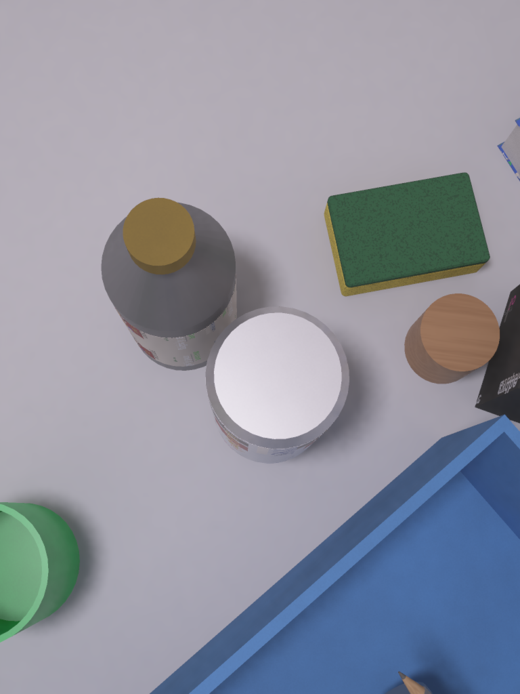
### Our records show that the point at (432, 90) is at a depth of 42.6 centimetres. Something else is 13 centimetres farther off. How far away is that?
That comes to 55.6 centimetres.

